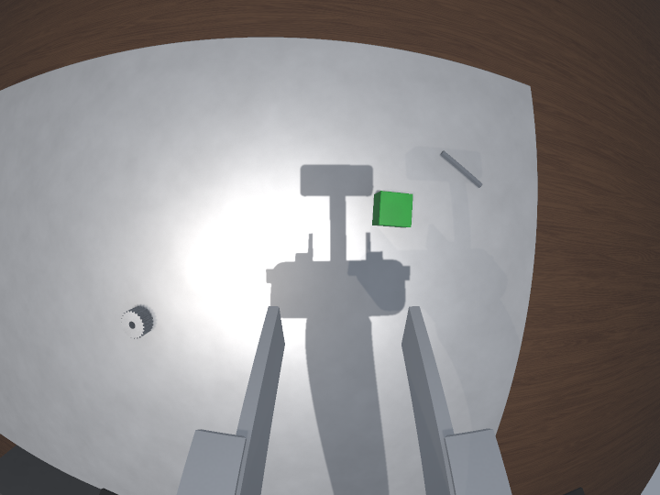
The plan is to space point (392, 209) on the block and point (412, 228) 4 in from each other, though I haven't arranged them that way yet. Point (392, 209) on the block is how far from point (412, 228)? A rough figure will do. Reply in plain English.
I get 2 in.

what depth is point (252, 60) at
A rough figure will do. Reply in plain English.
Looks like 12 in.

